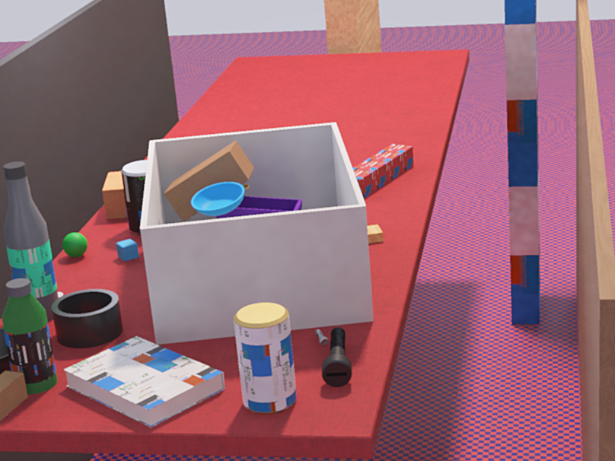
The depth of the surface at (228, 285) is 1.76m.
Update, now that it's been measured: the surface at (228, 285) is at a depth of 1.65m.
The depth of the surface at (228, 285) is 1.65m.
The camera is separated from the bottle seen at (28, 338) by 1.54m.
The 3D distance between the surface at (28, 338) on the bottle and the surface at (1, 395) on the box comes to 0.08m.
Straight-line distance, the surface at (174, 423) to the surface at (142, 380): 0.08m.
